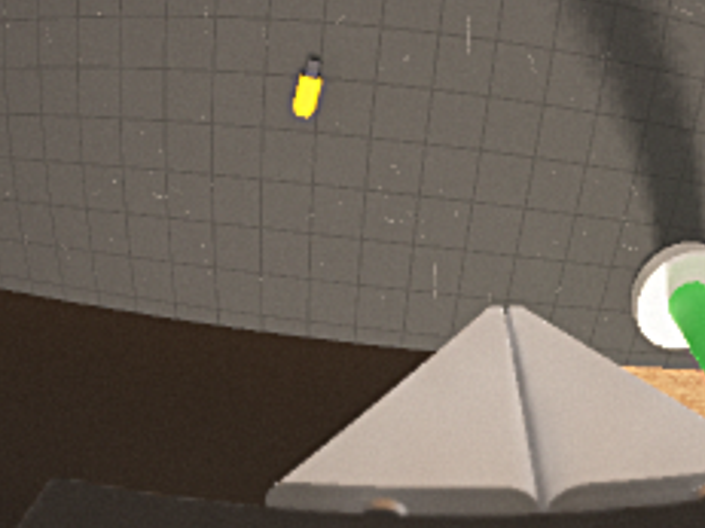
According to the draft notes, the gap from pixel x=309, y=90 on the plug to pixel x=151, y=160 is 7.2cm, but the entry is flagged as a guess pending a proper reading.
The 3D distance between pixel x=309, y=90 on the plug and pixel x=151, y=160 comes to 14.2cm.
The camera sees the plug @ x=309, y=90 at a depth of 38.3cm.
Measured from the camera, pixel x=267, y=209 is 43.8cm away.
